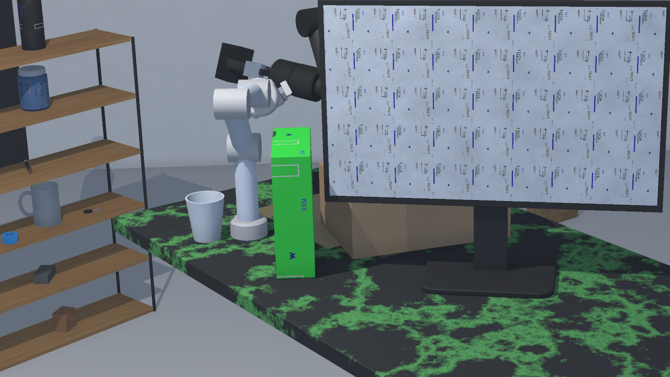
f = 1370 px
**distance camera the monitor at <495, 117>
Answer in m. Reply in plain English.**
The depth is 2.22 metres.

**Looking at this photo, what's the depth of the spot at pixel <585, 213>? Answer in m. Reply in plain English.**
That's 4.5 metres.

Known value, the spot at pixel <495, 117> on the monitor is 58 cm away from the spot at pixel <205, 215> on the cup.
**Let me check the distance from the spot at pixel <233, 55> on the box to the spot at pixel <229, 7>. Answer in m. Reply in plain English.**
It comes to 1.88 metres.

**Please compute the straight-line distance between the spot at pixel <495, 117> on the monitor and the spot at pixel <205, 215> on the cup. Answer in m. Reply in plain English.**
It's 0.58 metres, as stated.

